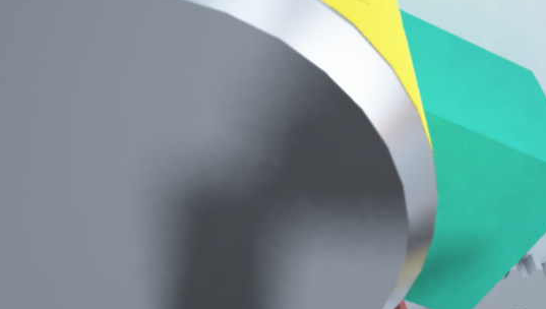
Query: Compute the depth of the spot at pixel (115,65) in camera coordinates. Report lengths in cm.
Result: 6 cm
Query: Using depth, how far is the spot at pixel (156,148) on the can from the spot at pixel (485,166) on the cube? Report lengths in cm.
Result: 9 cm
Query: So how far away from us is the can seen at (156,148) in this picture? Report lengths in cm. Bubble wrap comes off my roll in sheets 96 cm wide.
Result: 7 cm
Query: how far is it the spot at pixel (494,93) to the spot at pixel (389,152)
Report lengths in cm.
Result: 10 cm
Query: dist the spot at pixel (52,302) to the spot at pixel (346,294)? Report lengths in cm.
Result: 4 cm
